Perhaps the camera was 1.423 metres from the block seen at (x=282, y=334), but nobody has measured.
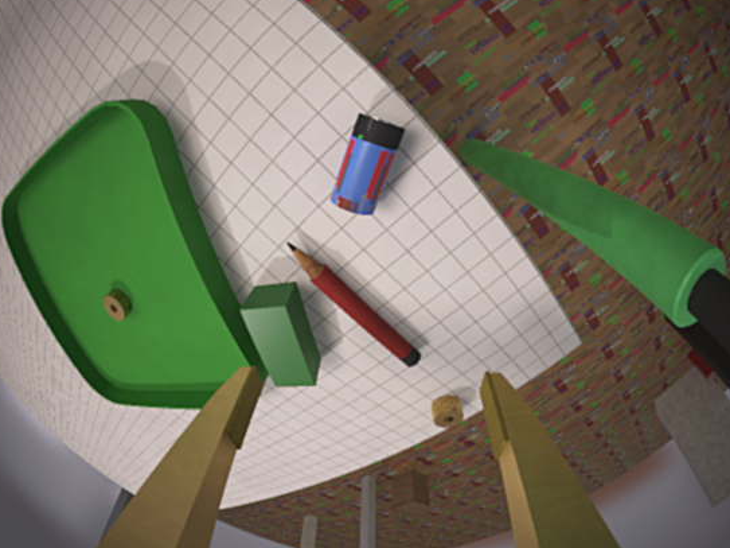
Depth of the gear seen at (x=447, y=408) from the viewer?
0.253 metres

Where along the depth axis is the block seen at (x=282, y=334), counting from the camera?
0.2 metres

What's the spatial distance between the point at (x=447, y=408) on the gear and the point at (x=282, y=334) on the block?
0.154 metres

